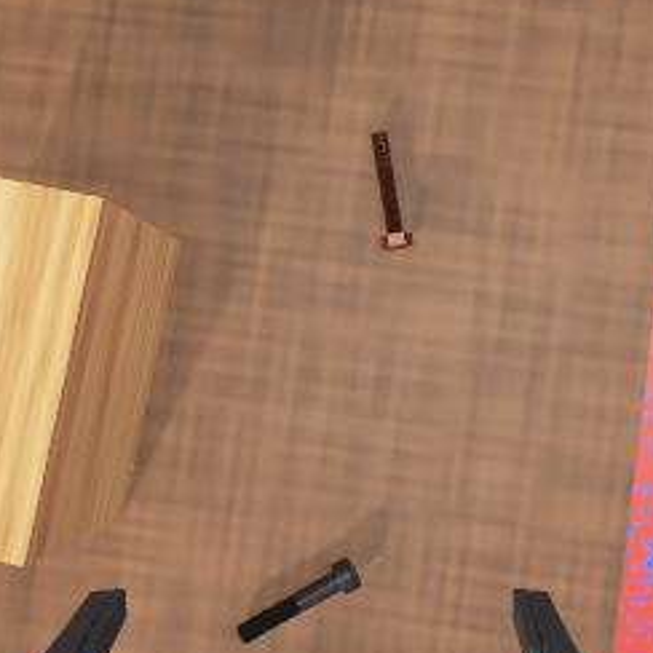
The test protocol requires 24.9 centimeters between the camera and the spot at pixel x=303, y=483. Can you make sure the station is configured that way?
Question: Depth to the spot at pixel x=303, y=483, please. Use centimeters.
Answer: 26.7

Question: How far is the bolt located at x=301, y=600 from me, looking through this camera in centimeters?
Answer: 25.8

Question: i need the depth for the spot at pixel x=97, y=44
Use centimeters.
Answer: 28

